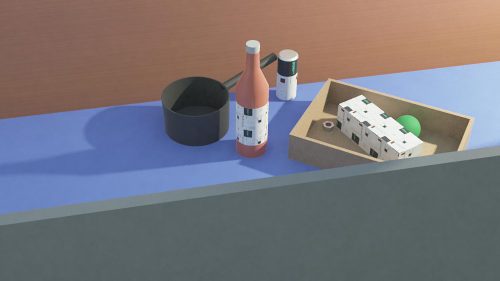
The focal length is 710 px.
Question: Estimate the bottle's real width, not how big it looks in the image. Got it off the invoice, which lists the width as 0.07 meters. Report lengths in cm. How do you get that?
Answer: Actual size = 7.0 cm (from the question)
There's nothing to calculate: the width is 7.0 cm.
